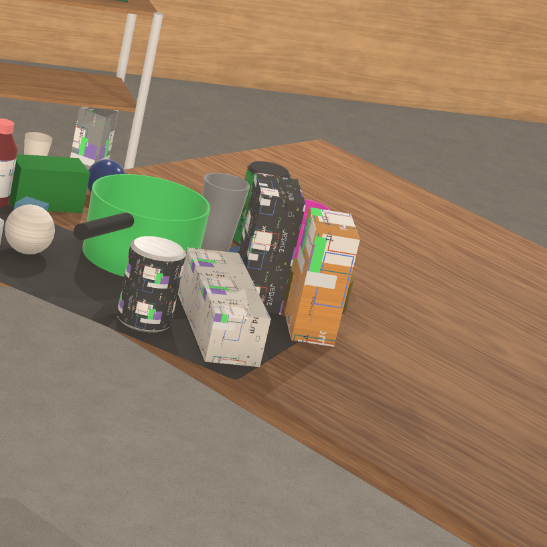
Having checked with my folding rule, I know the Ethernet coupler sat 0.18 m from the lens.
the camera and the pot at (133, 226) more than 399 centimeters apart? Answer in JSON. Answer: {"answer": false}
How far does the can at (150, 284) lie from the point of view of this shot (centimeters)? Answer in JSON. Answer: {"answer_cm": 268}
